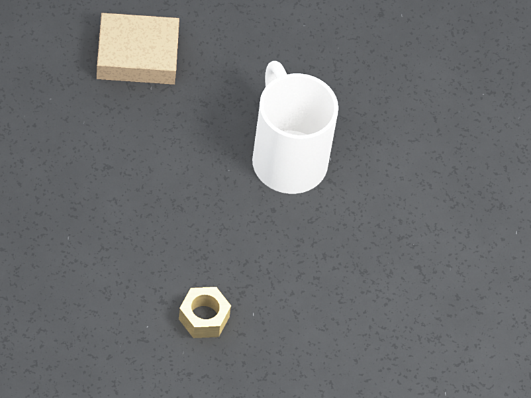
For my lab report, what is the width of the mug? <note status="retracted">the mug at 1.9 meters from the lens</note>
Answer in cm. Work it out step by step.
Distance from the camera ≈ 224.1 cm
Endpoints: (257, 123), (332, 136)
Apparent size = sqrt((332 - 257)^2 + (136 - 123)^2) = 76 px
Focal length ≈ 2550 px
True size = distance from the camera * apparent size / focal length = 224.1 * 76 / 2550 = 6.7 cm
